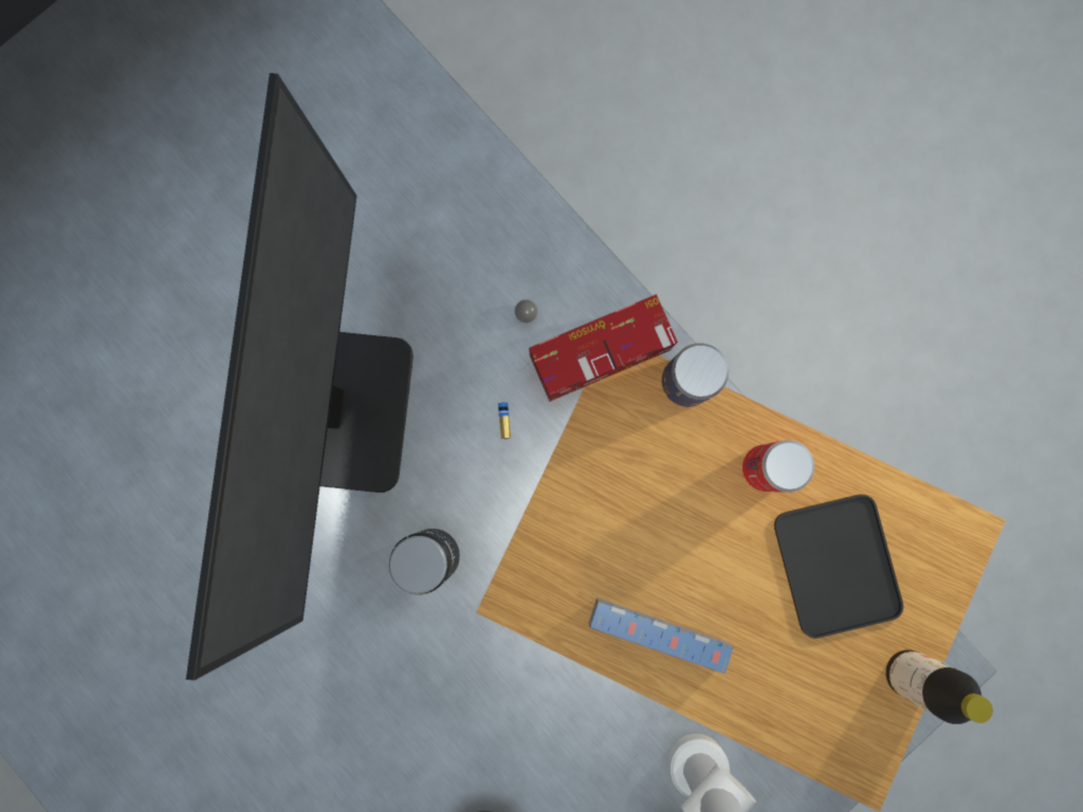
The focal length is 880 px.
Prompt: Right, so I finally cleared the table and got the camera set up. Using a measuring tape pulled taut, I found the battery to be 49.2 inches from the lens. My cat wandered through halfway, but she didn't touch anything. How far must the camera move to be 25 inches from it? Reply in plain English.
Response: Going by the figure you gave, it's 24.2 inches.

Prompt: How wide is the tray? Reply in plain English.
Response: 5.8 inches

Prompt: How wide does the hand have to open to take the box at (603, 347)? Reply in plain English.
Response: 3 inches

